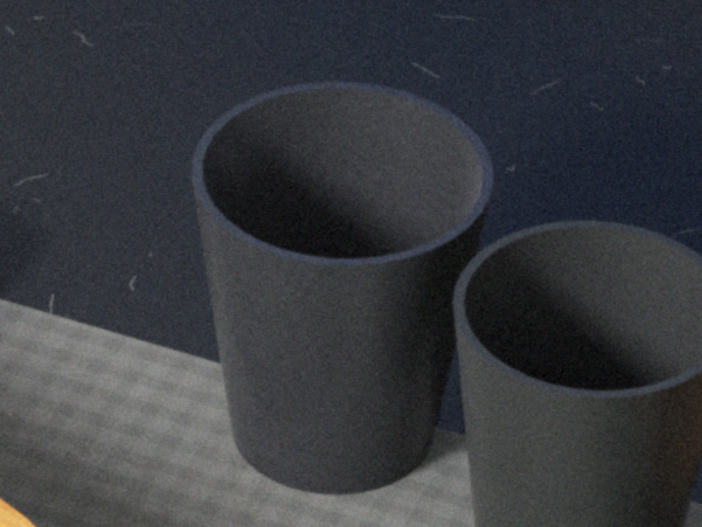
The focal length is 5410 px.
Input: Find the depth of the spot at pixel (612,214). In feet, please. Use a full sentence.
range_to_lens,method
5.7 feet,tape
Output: The spot at pixel (612,214) has a depth from the camera of 5.7 feet.
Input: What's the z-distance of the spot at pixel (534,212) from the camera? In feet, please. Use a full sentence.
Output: The camera is separated from the spot at pixel (534,212) by 5.7 feet.
